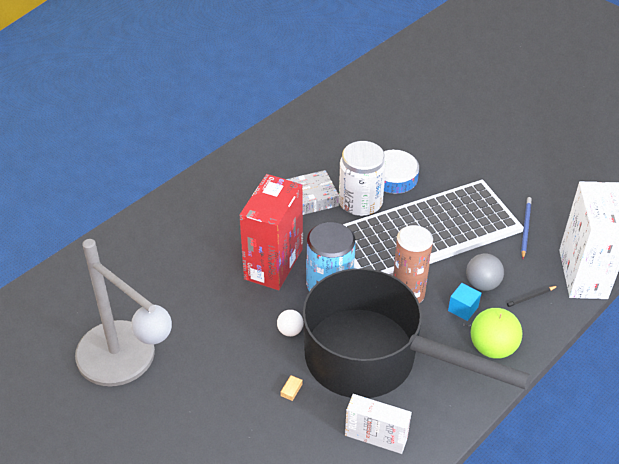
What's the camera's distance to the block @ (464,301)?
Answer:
Estimated at 4.6 feet.
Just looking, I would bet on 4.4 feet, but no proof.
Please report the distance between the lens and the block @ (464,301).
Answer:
Around 4.6 feet.
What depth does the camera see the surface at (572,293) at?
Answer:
The camera is 4.8 feet from the surface at (572,293).
